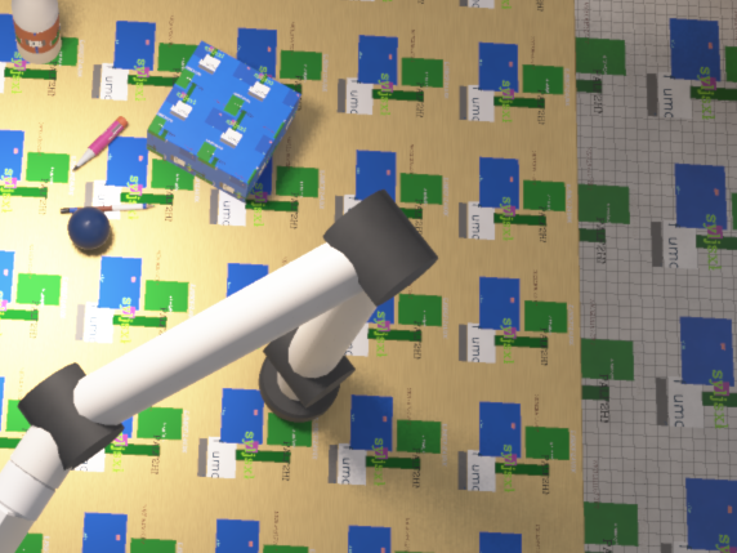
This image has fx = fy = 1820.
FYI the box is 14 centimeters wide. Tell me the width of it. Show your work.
Physical size = 14.0 cm (as stated)
There's nothing to calculate: the width is 14.0 cm.
